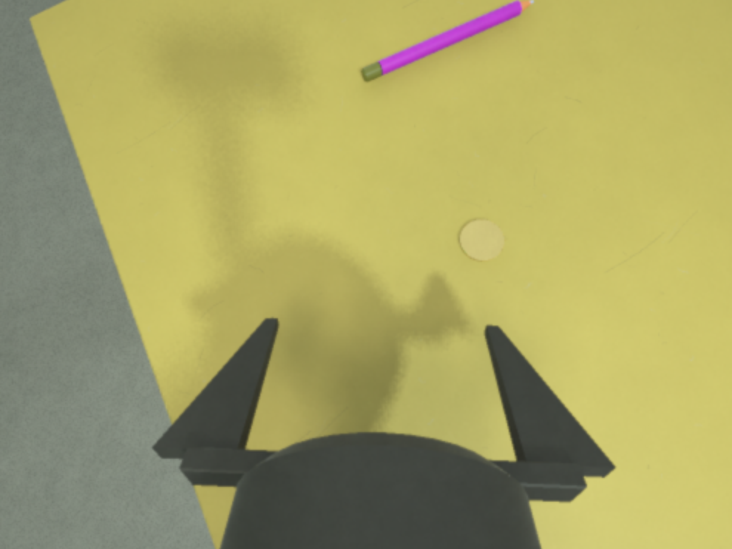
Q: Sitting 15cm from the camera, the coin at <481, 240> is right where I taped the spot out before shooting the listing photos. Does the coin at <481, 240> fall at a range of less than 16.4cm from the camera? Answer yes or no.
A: Yes.
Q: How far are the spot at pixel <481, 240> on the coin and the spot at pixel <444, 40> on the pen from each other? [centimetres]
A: 9.9
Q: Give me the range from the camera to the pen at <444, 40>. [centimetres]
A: 17.2
